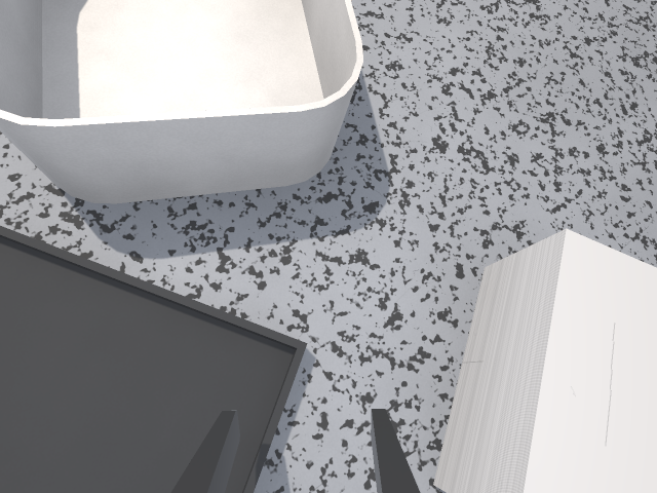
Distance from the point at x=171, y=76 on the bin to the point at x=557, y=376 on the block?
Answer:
Approximately 182 mm.
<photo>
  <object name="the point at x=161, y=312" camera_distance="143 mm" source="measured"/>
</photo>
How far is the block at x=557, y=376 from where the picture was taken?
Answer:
Approximately 113 mm.
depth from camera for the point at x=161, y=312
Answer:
143 mm.
